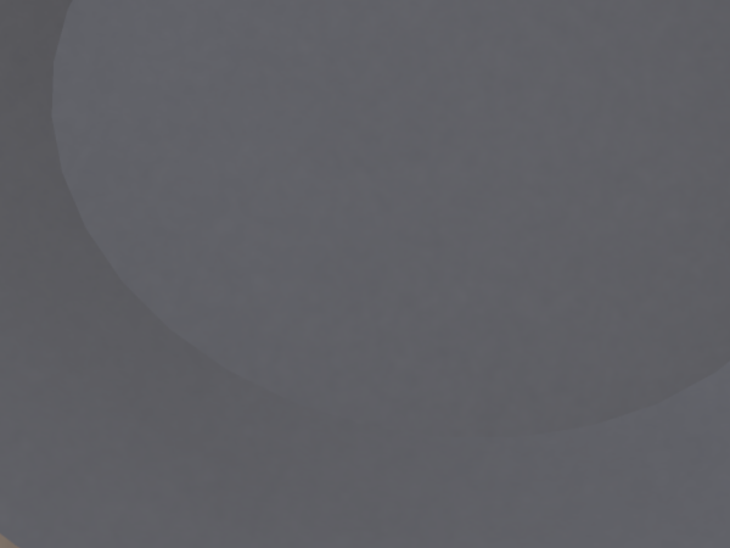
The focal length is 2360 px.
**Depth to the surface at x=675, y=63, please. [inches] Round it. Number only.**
11

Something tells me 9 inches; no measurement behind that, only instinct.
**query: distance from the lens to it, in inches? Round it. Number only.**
11

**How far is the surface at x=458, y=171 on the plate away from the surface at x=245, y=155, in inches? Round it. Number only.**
1

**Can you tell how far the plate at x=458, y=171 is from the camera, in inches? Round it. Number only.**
11

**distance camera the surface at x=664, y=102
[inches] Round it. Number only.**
11

